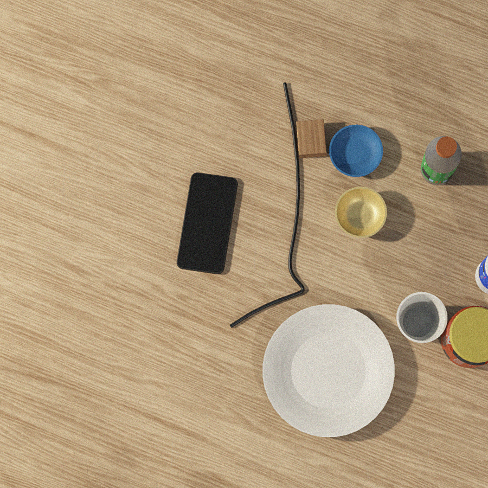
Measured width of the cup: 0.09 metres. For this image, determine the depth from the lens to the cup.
2.03 metres
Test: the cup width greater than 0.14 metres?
no
